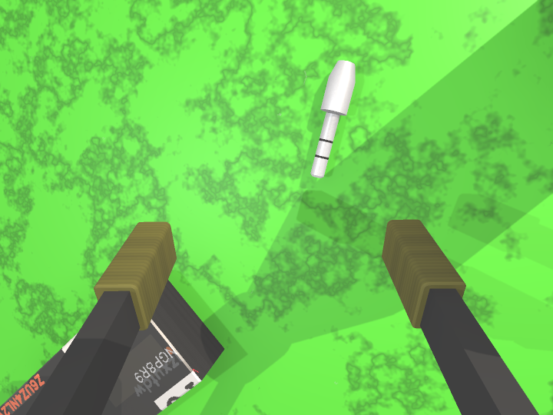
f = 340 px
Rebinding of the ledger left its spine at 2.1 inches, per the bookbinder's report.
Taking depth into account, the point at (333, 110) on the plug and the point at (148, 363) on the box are 5.8 inches apart.
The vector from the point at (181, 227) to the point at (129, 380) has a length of 3.1 inches.
